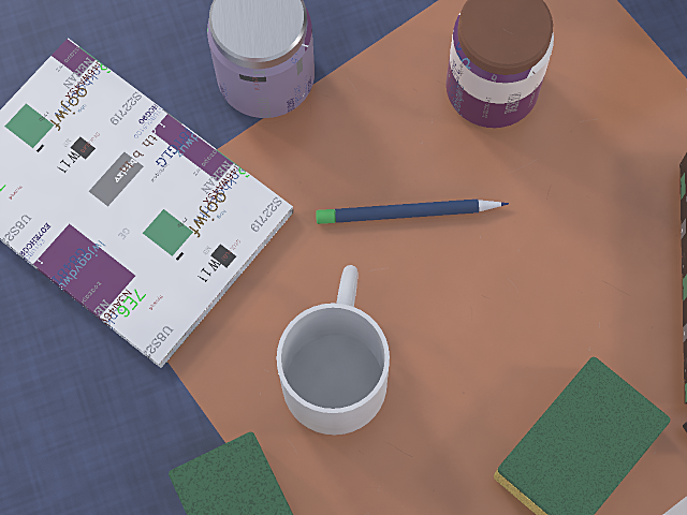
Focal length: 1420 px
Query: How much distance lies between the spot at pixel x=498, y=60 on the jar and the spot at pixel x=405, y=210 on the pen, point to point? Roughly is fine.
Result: I'd say 14 centimetres.
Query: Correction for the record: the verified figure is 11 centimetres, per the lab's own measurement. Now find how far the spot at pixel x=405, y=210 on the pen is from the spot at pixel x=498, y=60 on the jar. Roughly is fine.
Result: I get 11 centimetres.
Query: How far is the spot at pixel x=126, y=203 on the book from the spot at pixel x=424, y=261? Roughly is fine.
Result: Straight line: 18 centimetres.
